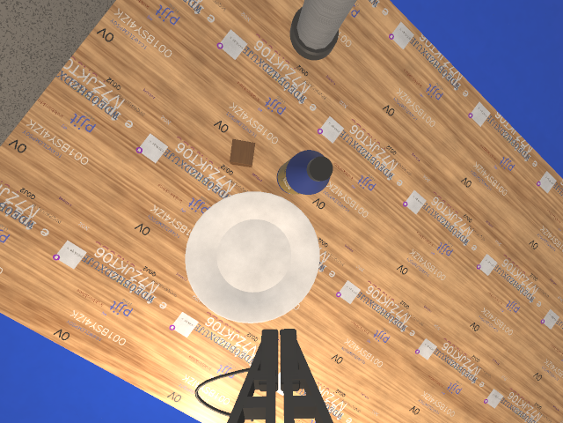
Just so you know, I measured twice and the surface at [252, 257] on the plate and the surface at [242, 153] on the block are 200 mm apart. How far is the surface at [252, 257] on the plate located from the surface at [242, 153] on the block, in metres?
0.2 metres
